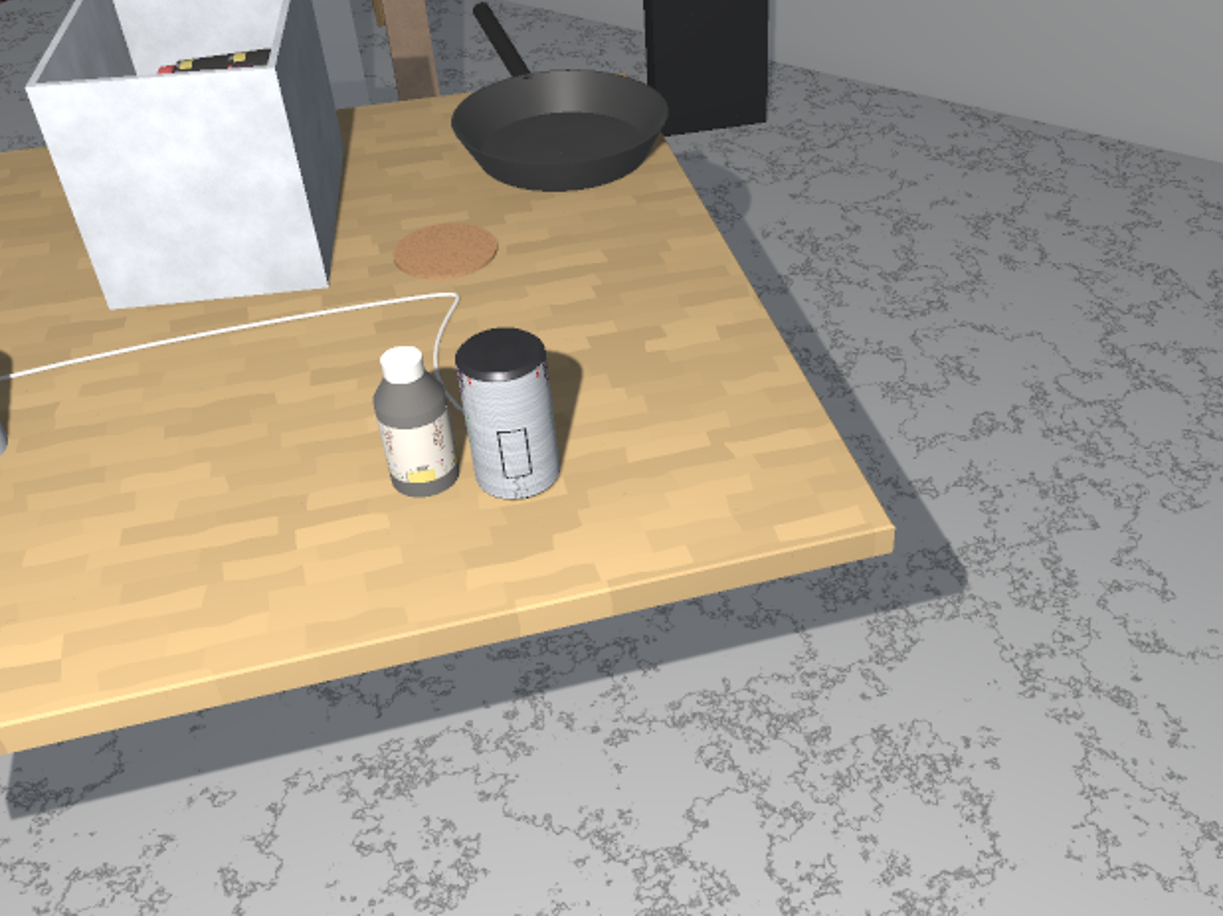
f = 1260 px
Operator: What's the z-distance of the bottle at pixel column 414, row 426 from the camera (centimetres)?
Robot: roughly 93.9 cm
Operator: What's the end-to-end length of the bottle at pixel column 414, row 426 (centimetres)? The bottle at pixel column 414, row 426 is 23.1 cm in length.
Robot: 23.1 cm
